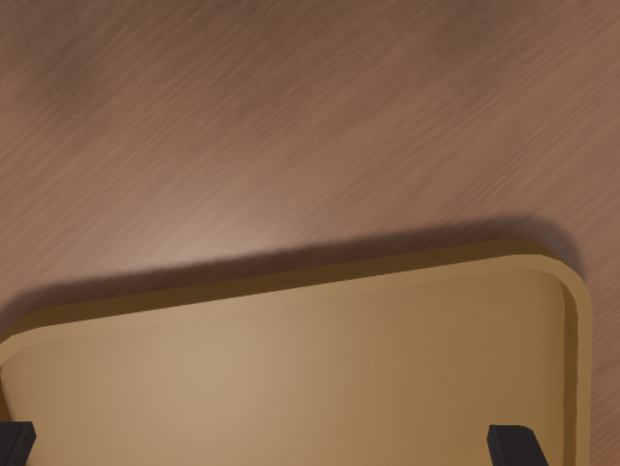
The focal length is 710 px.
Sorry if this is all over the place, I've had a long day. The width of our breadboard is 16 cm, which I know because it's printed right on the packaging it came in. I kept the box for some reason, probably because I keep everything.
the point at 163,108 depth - 19 cm
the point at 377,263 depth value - 20 cm
